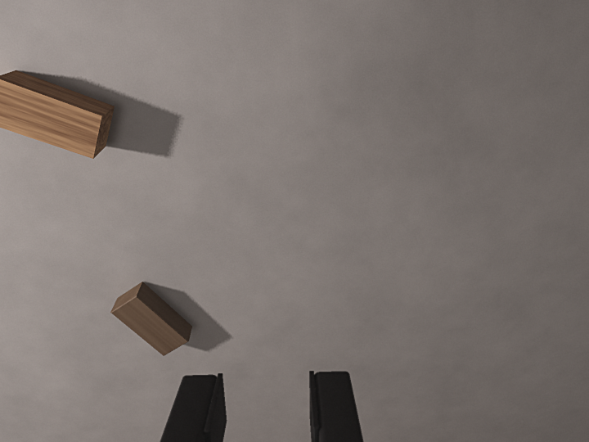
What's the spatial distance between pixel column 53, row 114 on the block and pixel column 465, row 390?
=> Around 51.1 centimetres
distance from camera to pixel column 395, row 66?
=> Around 32.3 centimetres
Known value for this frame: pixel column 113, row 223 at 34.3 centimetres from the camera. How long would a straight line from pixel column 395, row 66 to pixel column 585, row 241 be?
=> Around 23.9 centimetres
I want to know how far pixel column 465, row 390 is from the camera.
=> Around 46.4 centimetres
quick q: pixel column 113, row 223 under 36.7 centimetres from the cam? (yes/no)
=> Yes
